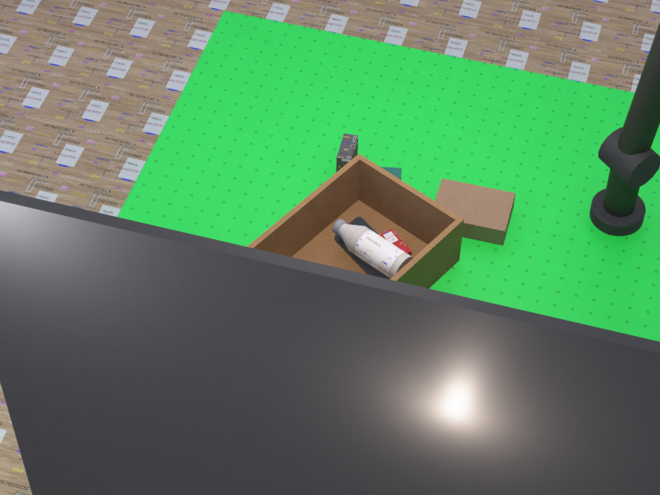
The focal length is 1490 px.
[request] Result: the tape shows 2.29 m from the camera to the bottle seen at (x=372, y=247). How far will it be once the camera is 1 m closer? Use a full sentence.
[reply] Going by the figure you gave, it's 1.29 m.
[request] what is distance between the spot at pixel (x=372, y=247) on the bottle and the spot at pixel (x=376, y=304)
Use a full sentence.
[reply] A string stretched from the spot at pixel (x=372, y=247) on the bottle to the spot at pixel (x=376, y=304) would measure 0.55 m.
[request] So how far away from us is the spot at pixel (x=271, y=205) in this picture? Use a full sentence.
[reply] Relative to the camera, the spot at pixel (x=271, y=205) sits at a depth of 2.45 m.
